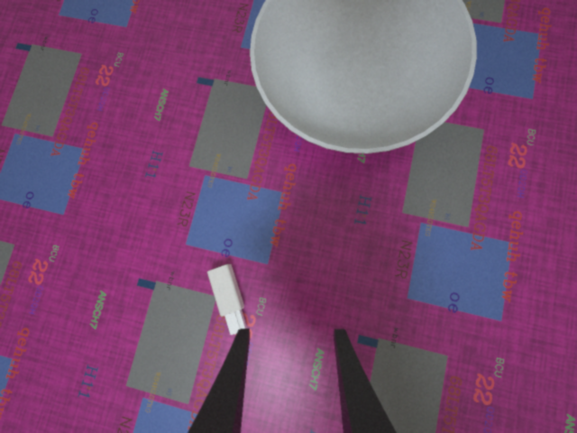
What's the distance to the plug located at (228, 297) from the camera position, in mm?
roughly 226 mm
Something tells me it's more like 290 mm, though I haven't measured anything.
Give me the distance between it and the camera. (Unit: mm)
roughly 226 mm
